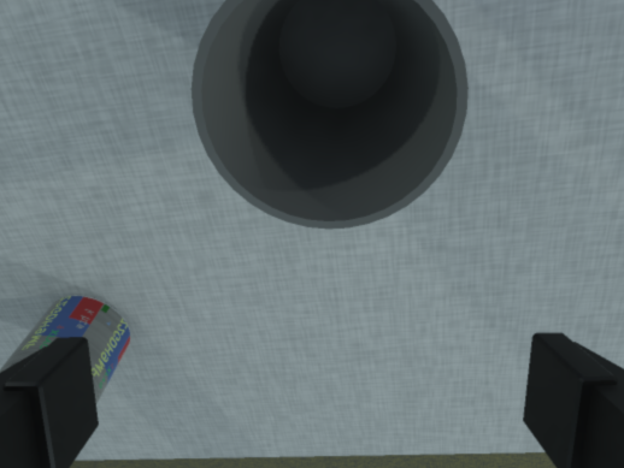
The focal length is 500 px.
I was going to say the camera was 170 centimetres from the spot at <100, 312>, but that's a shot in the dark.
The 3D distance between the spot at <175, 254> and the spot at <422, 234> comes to 13.8 centimetres.
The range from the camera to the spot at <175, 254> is 28.4 centimetres.
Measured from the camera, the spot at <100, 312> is 29.5 centimetres away.
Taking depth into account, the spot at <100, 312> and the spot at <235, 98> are 18.4 centimetres apart.
